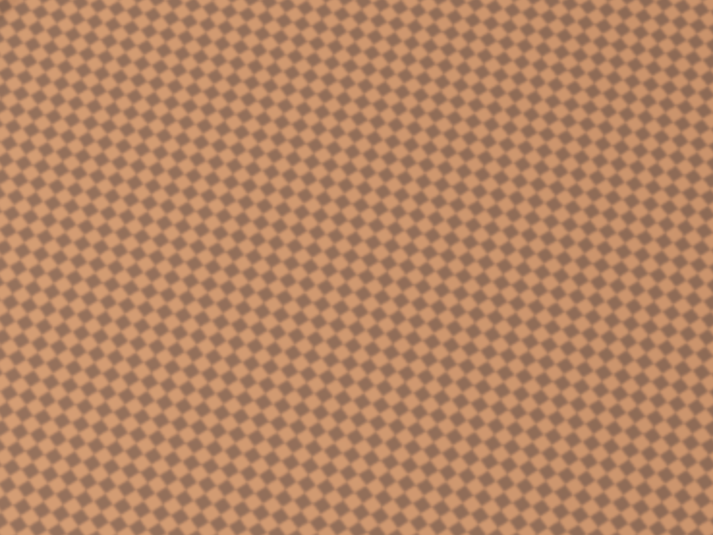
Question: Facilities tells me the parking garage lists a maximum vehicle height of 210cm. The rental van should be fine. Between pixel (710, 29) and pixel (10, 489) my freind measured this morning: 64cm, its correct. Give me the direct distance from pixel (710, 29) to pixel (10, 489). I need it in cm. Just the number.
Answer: 64

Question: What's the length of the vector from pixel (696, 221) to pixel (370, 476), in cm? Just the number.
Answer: 32

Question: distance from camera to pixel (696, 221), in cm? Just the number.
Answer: 292

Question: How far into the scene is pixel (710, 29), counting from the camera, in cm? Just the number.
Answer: 298

